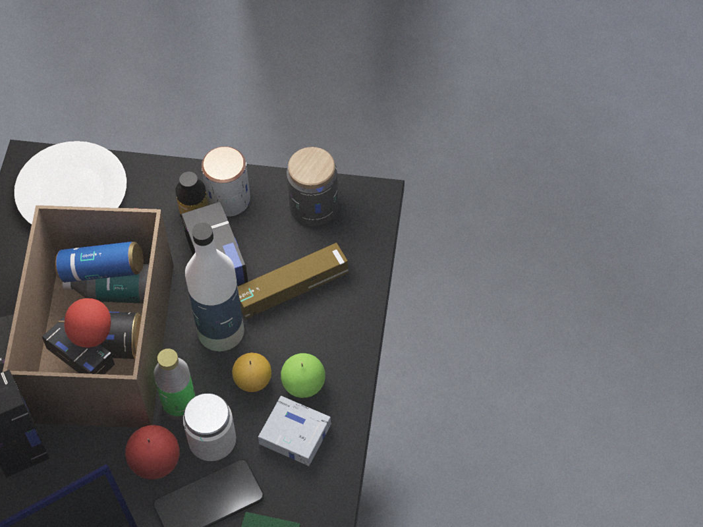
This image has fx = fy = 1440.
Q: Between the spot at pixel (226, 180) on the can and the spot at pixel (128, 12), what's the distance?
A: 138 cm
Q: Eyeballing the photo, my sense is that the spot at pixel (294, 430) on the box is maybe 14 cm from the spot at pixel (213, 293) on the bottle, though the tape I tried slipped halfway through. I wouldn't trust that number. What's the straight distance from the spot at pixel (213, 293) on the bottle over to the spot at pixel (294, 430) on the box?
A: 25 cm
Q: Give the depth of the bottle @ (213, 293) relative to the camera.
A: 217 cm
